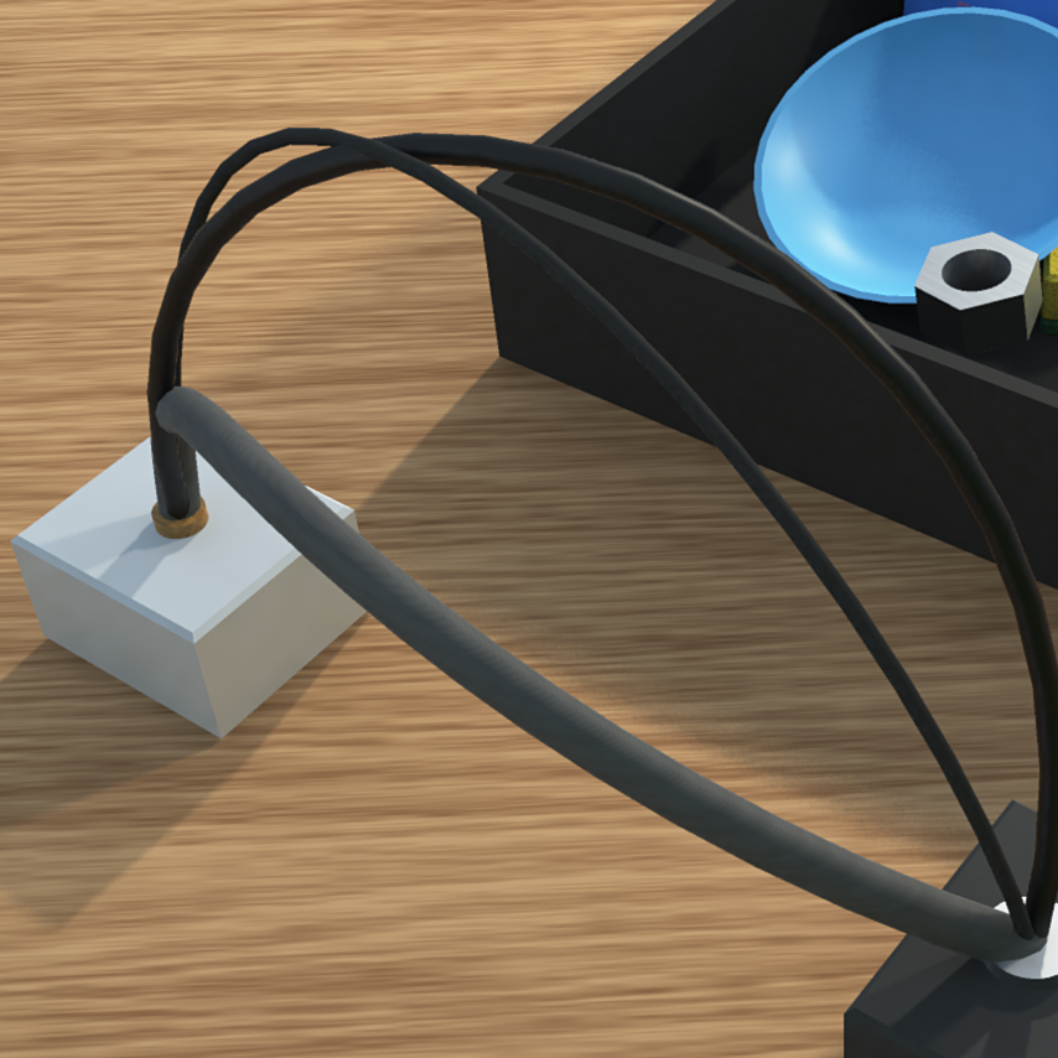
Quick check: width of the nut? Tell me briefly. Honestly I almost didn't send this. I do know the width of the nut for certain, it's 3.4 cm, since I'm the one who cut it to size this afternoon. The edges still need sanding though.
3.4 cm wide.
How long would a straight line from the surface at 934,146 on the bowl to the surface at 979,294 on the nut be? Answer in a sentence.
It comes to 10 cm.
